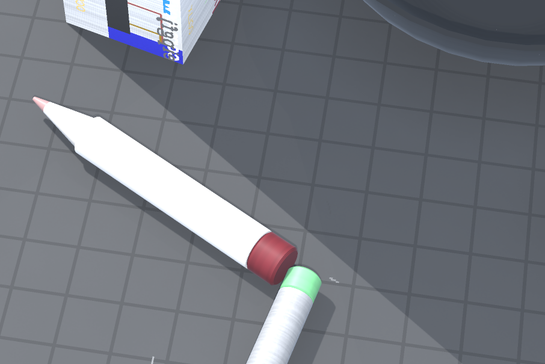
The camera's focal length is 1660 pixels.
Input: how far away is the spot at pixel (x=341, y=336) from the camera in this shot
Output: It's roughly 675 millimetres from the lens.
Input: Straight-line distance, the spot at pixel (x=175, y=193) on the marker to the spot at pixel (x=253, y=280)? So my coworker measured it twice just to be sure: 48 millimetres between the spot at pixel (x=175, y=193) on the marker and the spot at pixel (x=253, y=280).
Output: You said it's 48 millimetres.
